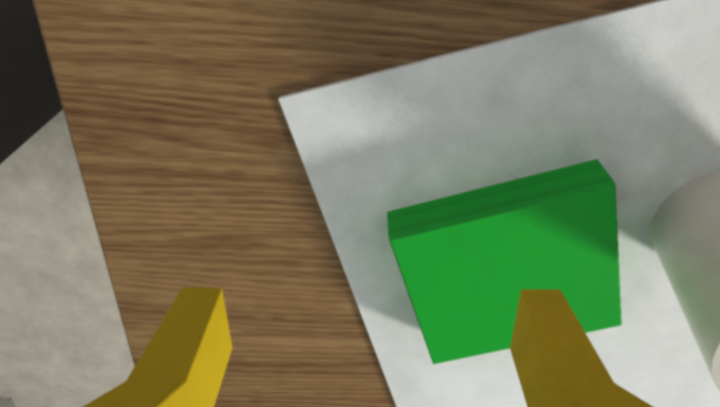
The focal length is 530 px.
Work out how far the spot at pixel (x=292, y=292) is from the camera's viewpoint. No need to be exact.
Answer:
The spot at pixel (x=292, y=292) has a depth from the camera of 11 inches.
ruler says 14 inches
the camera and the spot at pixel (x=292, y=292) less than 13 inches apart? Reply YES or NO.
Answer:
NO.
